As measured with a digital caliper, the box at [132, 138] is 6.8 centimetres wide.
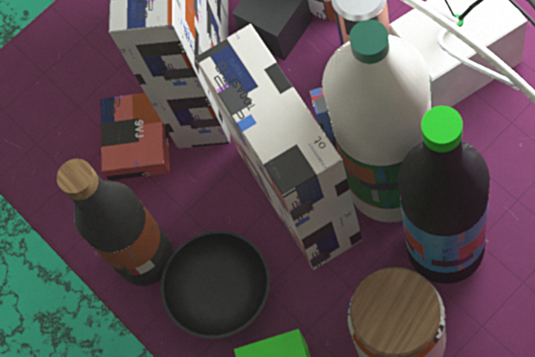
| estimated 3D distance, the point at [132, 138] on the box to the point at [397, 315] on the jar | 35.4 centimetres. |
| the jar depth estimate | 97.1 centimetres. |
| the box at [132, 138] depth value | 116.4 centimetres. |
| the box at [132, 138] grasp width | 6.8 centimetres. |
